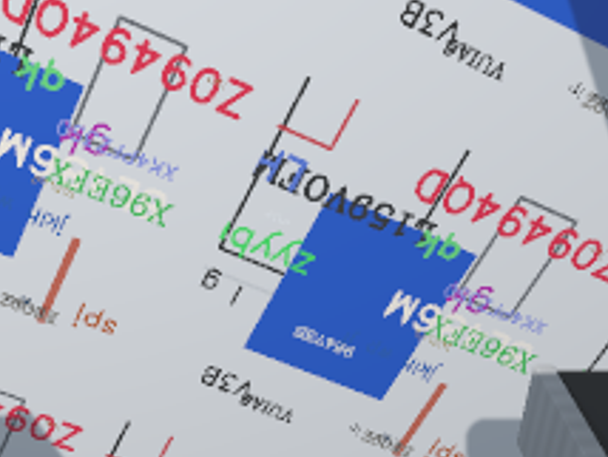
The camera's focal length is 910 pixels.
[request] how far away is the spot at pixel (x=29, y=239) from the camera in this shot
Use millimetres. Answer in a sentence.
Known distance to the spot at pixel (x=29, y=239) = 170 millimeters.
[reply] The camera is 170 millimeters from the spot at pixel (x=29, y=239).
